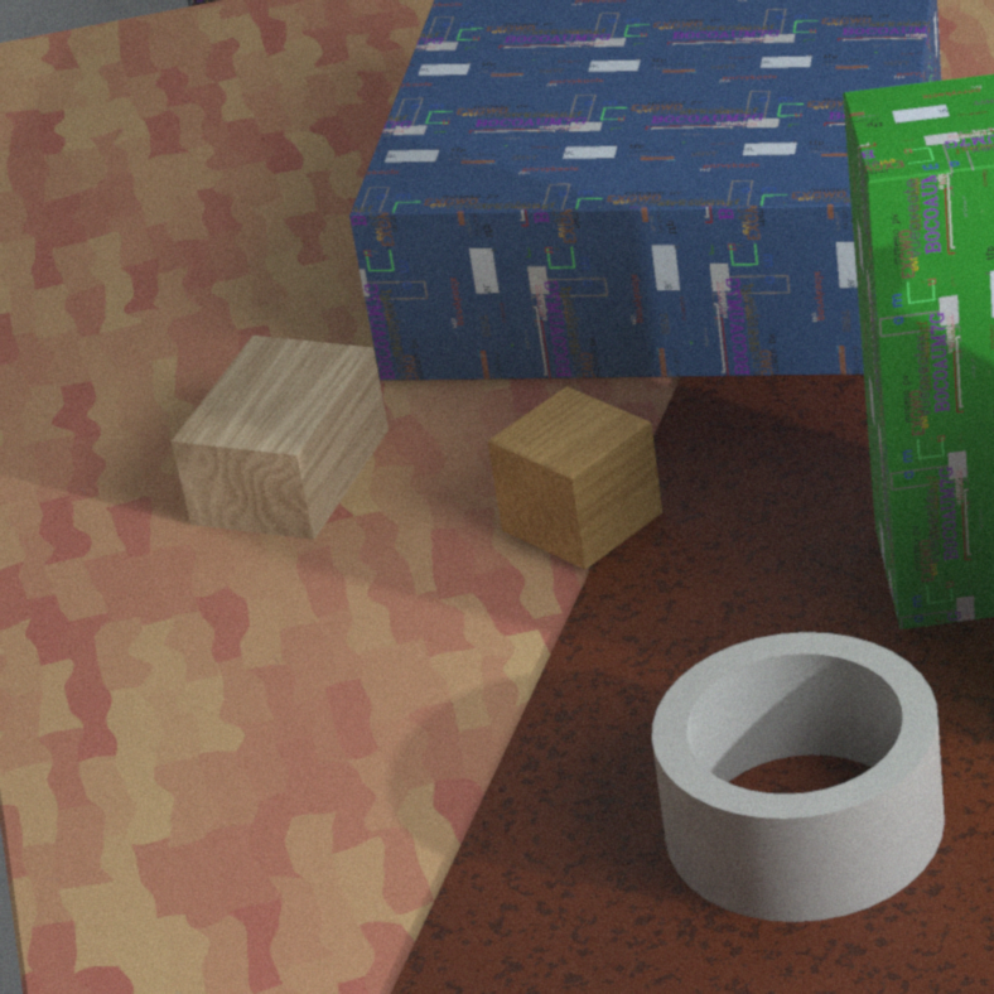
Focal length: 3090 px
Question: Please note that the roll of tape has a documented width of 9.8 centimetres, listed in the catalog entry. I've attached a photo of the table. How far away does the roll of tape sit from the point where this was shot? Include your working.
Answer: True size = 9.8 cm (from the question)
Edges: (658, 787), (940, 766)
Size in the image = √((940 − 658)² + (787 − 766)²) = 283 px
Distance from the camera = focal length × true size ÷ size in the image = 3090 × 9.8 ÷ 283 = 107.0 cm
